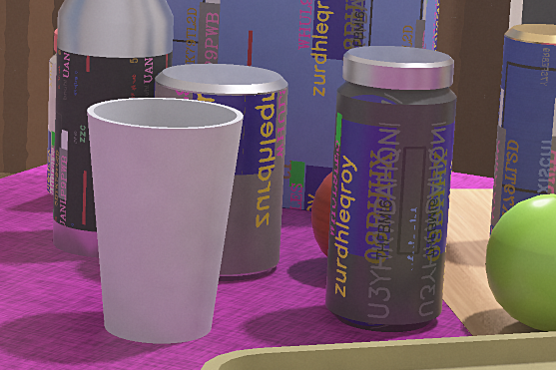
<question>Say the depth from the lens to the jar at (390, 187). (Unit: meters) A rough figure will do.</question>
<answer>Approx. 0.91 metres.</answer>
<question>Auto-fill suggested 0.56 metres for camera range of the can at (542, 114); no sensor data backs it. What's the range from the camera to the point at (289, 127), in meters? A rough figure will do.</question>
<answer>Approx. 1.15 metres.</answer>
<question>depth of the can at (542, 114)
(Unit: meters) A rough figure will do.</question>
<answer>Approx. 1.05 metres.</answer>
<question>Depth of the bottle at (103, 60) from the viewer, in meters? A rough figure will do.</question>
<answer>Approx. 1.01 metres.</answer>
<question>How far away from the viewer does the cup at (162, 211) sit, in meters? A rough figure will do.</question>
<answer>Approx. 0.87 metres.</answer>
